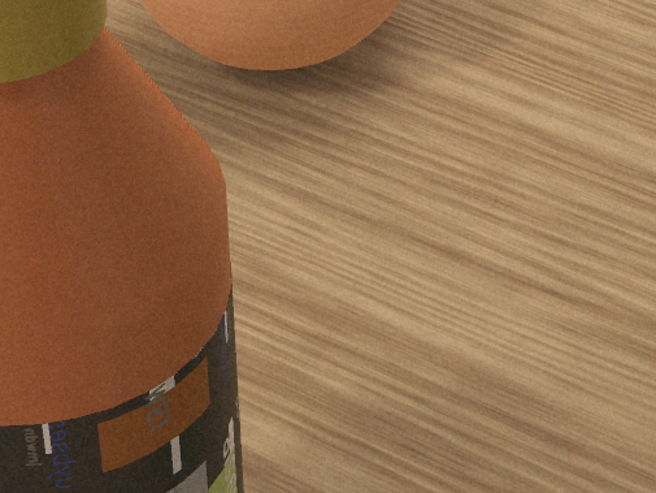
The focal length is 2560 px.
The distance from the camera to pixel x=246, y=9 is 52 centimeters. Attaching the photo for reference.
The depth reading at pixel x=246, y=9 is 52 centimeters.
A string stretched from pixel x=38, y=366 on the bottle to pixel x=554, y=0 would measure 25.9 centimeters.
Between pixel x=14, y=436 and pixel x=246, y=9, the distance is 18.7 centimeters.
